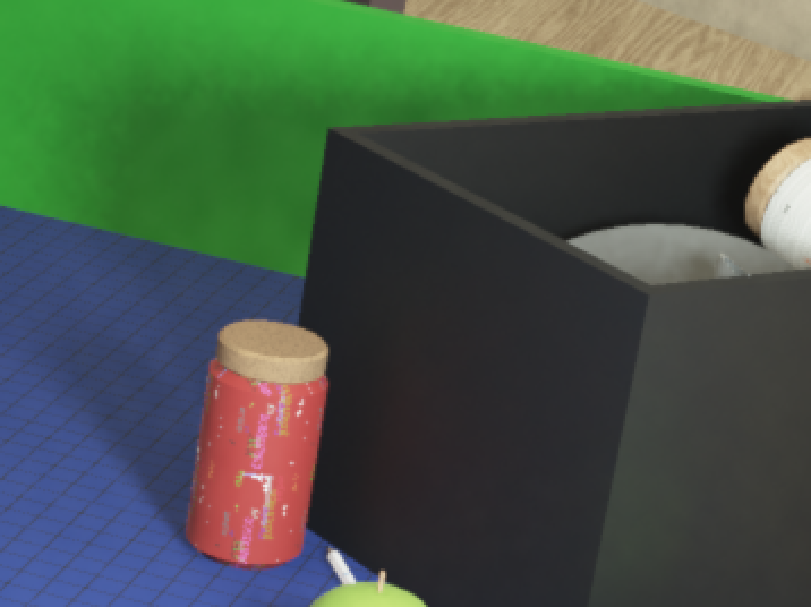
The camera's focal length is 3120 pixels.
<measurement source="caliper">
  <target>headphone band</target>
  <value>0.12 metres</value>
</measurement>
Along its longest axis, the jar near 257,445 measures 0.13 metres.
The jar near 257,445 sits 1.63 metres from the camera.
